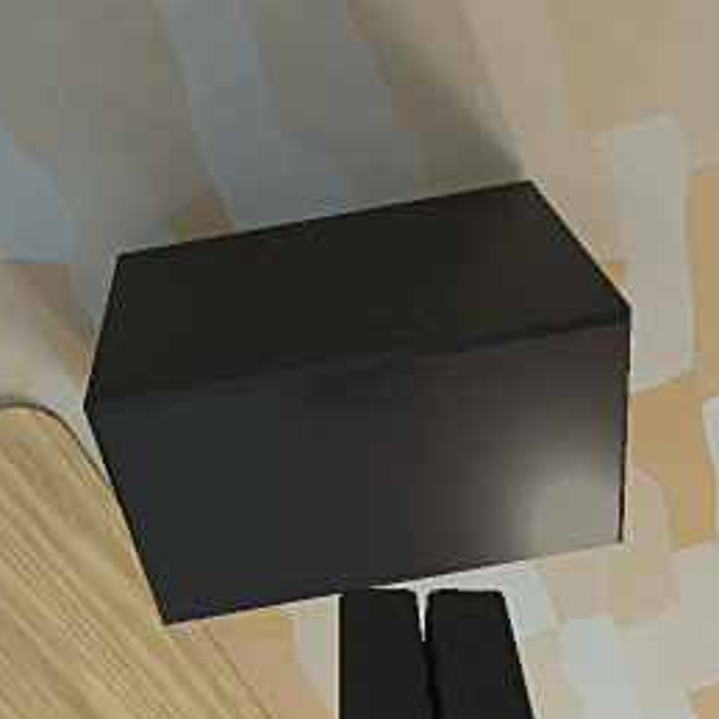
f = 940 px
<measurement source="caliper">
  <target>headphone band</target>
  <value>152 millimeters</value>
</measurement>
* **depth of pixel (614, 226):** 187 millimeters
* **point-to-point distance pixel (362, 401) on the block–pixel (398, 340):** 10 millimeters
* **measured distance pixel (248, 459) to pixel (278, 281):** 34 millimeters
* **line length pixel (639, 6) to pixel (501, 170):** 35 millimeters
